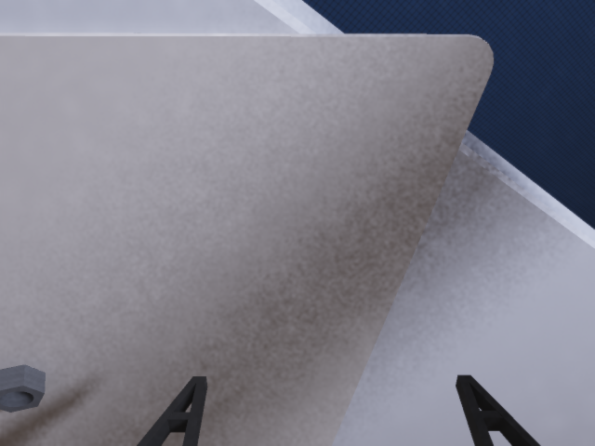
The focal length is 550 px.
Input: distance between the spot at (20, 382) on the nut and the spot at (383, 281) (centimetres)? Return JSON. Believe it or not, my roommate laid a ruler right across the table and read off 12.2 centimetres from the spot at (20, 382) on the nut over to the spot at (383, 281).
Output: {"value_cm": 12.2}
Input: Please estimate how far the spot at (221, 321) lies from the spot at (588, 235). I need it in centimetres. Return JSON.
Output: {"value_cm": 15}
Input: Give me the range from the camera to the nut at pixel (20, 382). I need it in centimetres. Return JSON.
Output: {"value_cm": 16.8}
